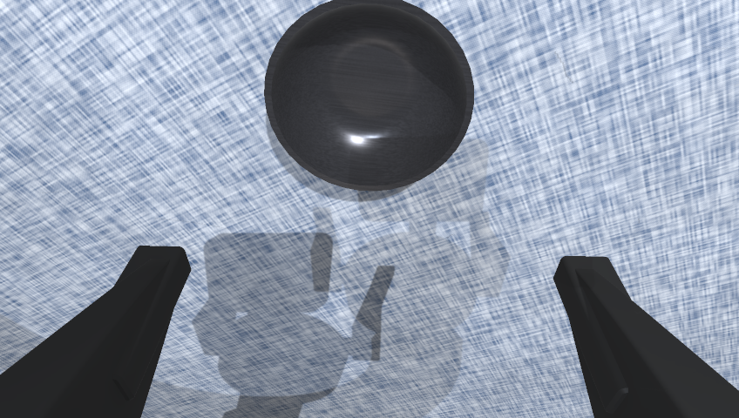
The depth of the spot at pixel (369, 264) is 28.5 centimeters.
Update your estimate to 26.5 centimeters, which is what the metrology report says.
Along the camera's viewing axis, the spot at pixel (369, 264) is 26.5 centimeters out.
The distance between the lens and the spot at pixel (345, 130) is 20.3 centimeters.
